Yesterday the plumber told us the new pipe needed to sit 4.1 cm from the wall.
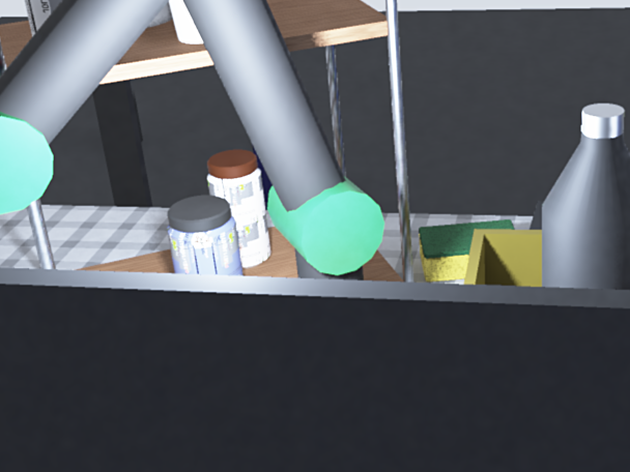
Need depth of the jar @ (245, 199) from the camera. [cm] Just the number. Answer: 119.2
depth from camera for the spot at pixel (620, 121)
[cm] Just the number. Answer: 75.4
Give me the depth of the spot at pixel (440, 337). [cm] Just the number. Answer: 59.7
